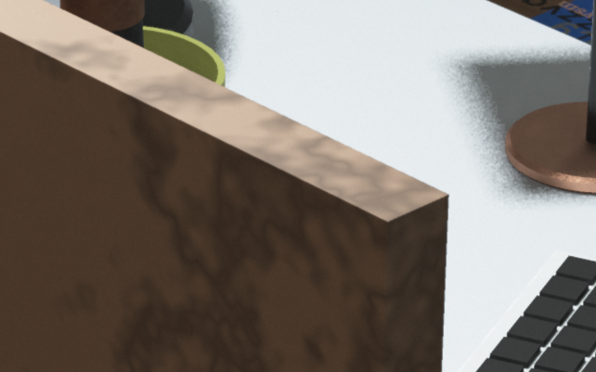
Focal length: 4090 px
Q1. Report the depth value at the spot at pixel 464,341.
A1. 1.68 metres

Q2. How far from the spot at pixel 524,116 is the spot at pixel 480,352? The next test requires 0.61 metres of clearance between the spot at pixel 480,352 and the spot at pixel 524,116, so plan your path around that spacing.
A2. 0.23 metres

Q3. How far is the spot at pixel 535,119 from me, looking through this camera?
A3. 1.85 metres

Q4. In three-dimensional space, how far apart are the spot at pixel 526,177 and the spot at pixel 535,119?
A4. 0.04 metres

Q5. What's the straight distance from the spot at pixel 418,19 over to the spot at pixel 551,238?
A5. 0.23 metres

